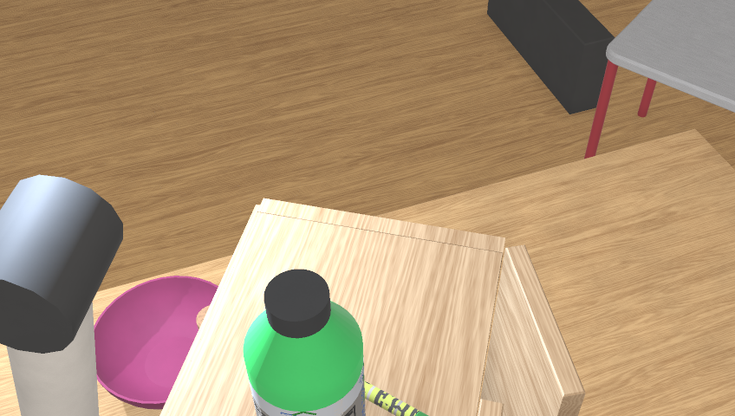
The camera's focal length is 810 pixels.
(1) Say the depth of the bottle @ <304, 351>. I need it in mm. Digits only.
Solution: 375
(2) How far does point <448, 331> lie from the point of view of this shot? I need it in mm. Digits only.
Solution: 515
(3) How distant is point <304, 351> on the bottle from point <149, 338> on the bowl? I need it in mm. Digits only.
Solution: 761
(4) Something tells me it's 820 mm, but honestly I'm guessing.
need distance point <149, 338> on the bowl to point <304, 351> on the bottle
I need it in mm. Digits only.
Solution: 761
